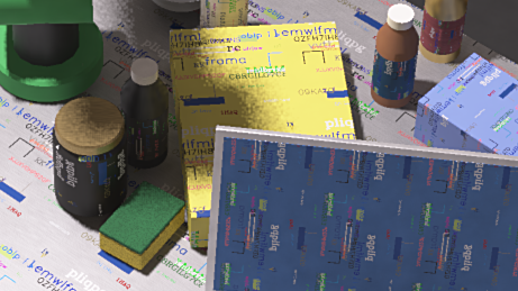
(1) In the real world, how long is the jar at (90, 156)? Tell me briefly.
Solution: The true length of the jar at (90, 156), not its pixel size, is 0.14 m.
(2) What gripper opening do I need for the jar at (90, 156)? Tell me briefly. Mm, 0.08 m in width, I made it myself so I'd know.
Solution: For the jar at (90, 156), the width is 0.08 m.
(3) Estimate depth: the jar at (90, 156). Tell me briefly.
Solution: Along the camera's viewing axis, the jar at (90, 156) is 2.56 m out.
